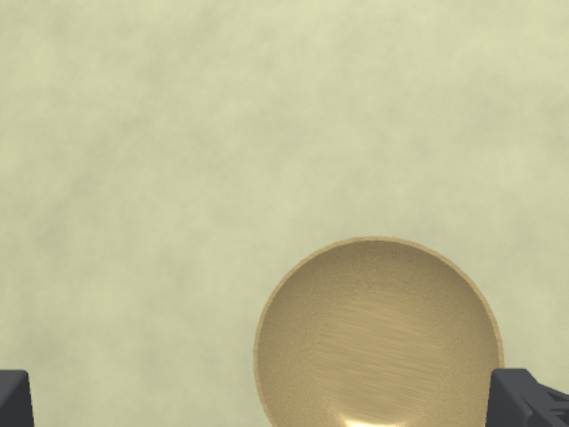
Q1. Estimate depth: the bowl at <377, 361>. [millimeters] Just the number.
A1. 419

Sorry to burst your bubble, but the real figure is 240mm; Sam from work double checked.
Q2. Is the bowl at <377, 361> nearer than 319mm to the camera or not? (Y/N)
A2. Y

